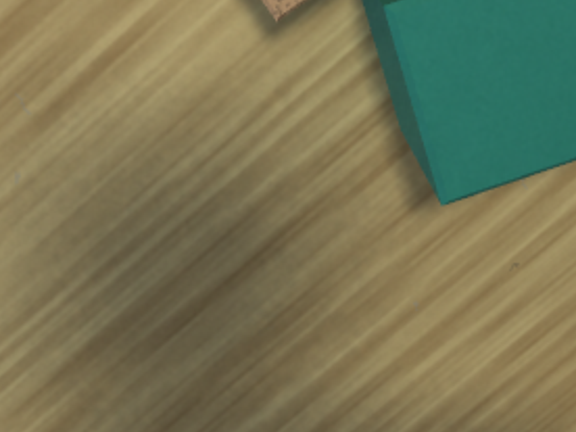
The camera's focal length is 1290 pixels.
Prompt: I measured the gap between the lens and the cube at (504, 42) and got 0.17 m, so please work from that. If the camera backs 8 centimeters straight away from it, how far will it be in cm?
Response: 25 centimeters

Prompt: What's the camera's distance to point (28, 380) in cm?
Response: 21.9 centimeters

